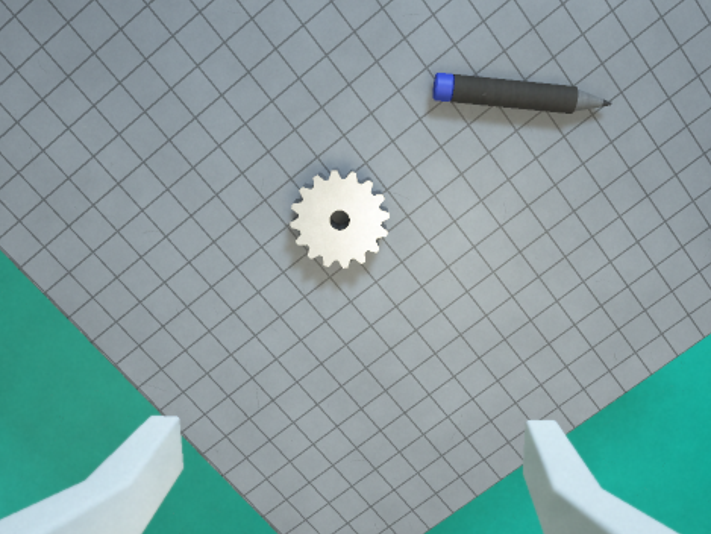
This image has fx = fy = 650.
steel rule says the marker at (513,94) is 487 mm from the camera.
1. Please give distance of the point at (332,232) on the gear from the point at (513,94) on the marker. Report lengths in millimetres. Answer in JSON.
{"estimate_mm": 171}
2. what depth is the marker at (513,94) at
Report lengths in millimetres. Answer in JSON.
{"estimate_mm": 487}
